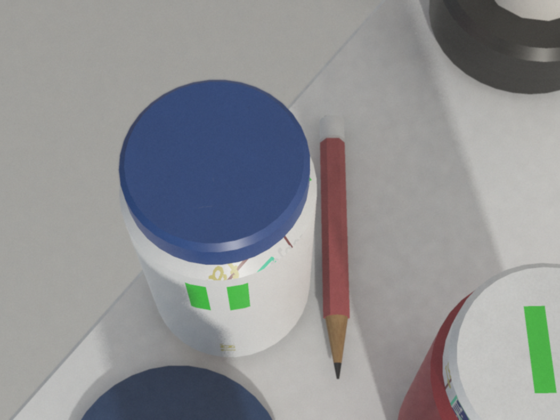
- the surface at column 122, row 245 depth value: 136.2 centimetres.
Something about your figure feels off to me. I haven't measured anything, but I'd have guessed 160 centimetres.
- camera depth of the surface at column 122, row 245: 136.2 centimetres.
